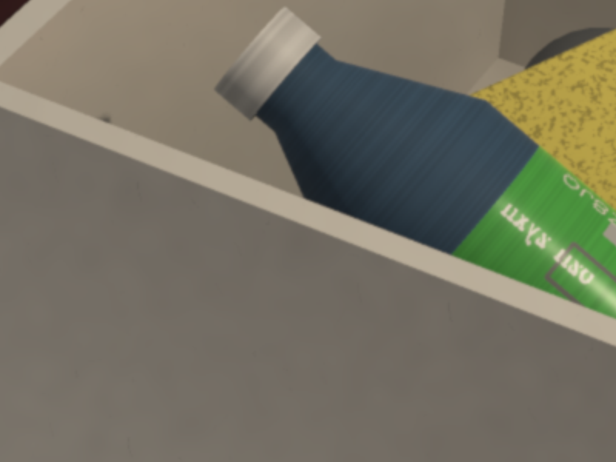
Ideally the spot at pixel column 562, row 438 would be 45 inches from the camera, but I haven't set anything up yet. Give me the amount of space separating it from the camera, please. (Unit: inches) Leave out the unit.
33.8

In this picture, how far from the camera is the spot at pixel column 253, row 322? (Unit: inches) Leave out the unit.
35.1

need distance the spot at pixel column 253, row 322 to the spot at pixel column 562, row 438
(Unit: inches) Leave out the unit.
3.5

